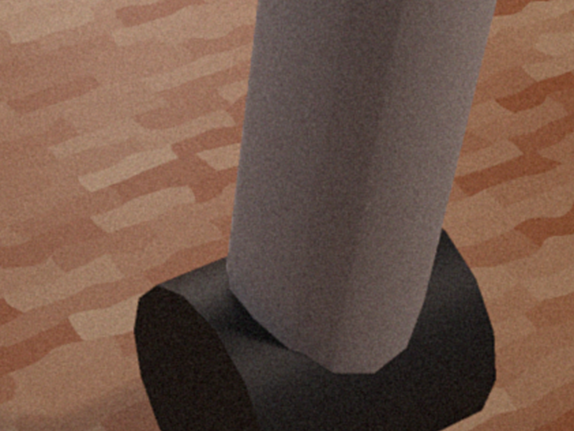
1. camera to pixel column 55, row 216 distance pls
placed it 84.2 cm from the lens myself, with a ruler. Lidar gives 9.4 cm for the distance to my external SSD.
Depth: 84.2 cm.
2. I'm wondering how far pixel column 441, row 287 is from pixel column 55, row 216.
I get 30.3 cm.
